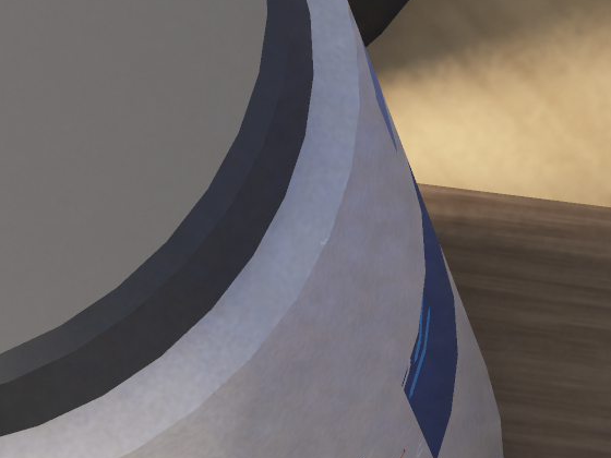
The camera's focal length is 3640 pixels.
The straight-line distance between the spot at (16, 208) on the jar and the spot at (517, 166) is 15 centimetres.
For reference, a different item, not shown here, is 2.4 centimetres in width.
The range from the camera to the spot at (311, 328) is 36 centimetres.
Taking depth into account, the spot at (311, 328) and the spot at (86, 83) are 4 centimetres apart.
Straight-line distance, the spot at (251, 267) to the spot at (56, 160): 2 centimetres.
